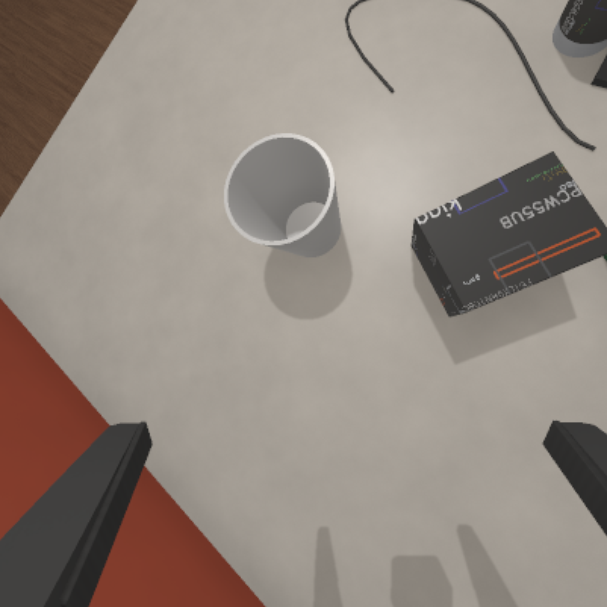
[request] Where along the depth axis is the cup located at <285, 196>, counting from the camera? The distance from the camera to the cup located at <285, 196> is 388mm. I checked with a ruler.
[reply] 388mm
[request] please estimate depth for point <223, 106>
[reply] 461mm
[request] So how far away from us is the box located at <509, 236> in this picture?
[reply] 275mm
